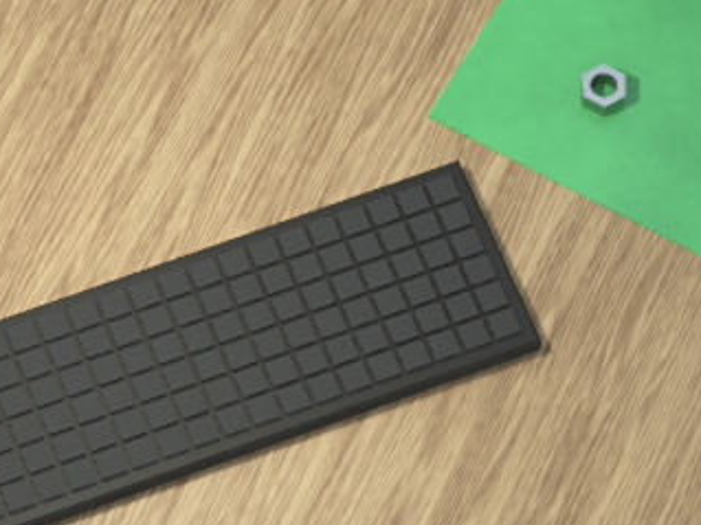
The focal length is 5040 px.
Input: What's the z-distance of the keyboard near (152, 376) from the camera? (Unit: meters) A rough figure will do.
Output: About 2.9 m
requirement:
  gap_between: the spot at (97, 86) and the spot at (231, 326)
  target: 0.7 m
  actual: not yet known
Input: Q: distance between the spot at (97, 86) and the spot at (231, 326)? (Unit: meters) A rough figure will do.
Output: About 0.2 m
